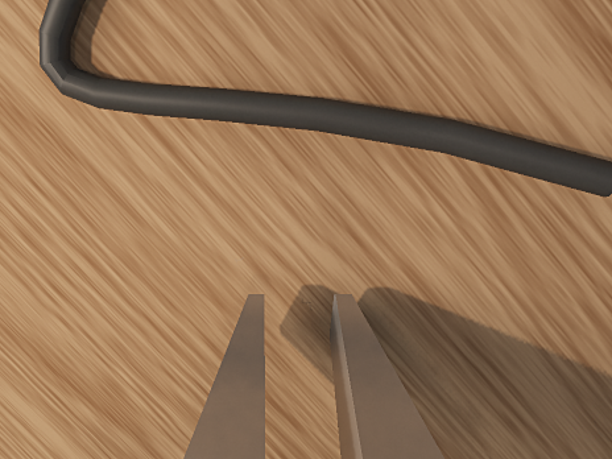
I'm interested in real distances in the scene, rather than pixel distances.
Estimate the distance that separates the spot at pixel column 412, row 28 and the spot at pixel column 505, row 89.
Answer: 21mm.
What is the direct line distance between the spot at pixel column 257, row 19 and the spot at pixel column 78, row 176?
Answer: 55mm.
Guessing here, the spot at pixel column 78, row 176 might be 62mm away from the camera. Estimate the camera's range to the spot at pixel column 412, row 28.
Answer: 108mm.
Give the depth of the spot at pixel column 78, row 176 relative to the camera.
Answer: 126mm.
